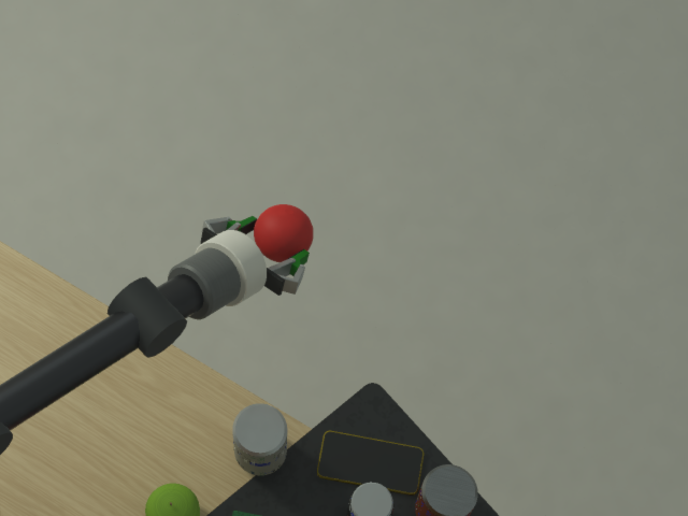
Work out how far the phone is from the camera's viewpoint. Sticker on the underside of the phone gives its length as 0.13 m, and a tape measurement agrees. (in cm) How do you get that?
Physical size ~ 13.0 cm (from the question)
Endpoints: (321, 453), (420, 472)
Size in pixels = sqrt((420 - 321)**2 + (472 - 453)**2) = 101 px
Focal length ~ 1540 px
Distance = focal length * physical size / size in pixels = 1540 * 13.0 / 101 = 198.2 cm
